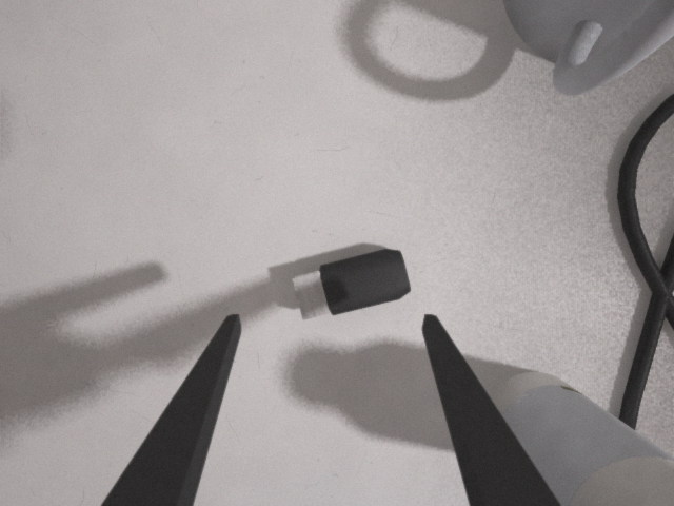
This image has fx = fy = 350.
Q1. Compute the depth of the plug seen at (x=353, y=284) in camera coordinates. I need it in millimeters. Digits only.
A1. 158

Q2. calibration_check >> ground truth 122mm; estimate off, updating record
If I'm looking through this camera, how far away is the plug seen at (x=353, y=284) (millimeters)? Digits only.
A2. 122

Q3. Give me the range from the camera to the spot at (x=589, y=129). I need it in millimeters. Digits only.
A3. 128

